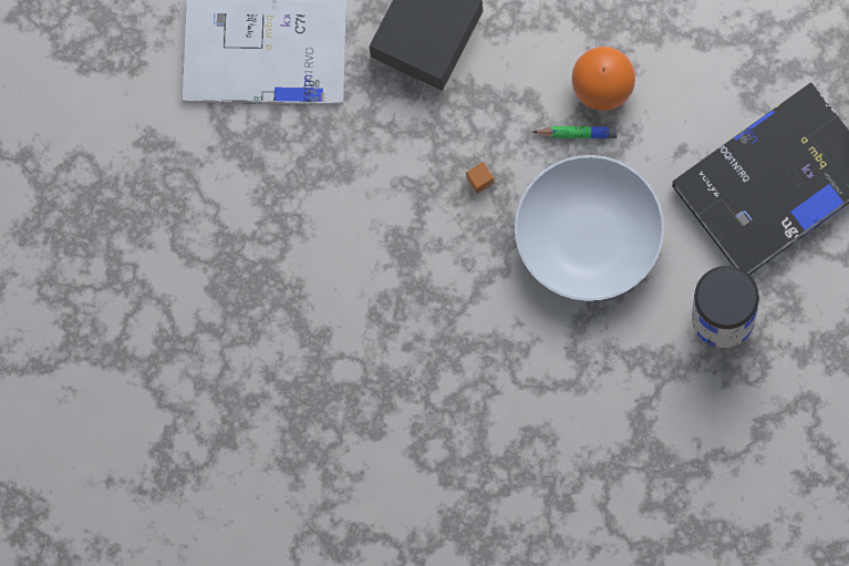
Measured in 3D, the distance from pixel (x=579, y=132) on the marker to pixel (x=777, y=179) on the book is 0.24 metres.
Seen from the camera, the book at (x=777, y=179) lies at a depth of 4.96 metres.
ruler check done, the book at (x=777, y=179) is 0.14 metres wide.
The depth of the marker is 4.92 metres.
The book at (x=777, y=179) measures 0.14 metres across.
